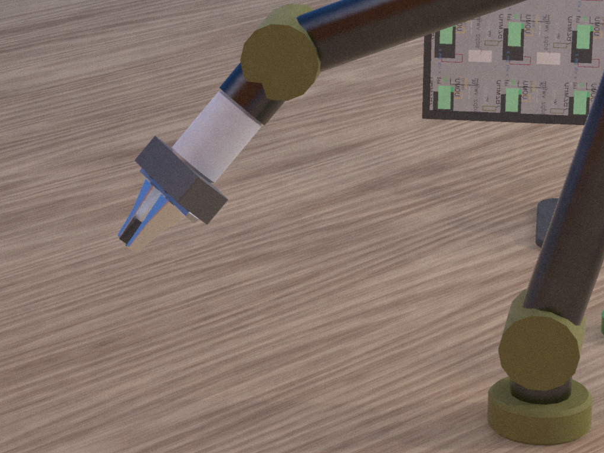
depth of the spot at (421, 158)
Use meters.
The depth is 2.88 meters.
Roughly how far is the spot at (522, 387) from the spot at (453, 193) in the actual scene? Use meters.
Estimated: 0.72 meters.
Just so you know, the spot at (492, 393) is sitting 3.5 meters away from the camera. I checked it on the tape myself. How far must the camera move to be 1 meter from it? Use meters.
Going by the figure you gave, it's 2.5 meters.
